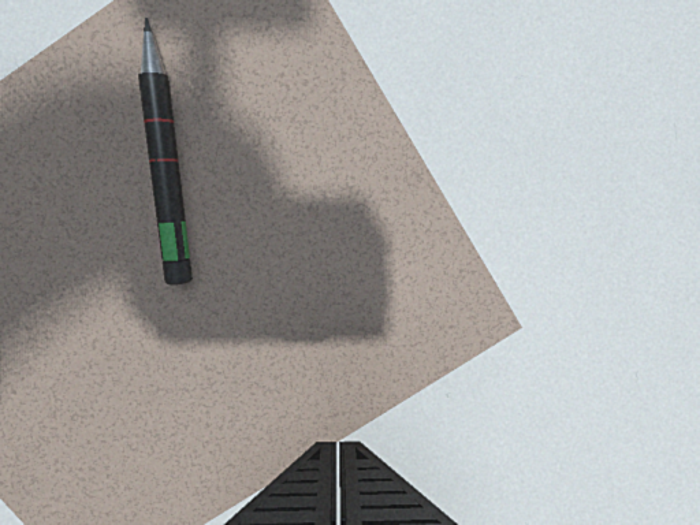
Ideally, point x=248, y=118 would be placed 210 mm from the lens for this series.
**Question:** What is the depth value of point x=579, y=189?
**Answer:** It's about 195 mm away.

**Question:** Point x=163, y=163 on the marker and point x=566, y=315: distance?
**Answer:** Around 197 mm.

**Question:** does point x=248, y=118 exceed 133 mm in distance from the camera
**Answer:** yes

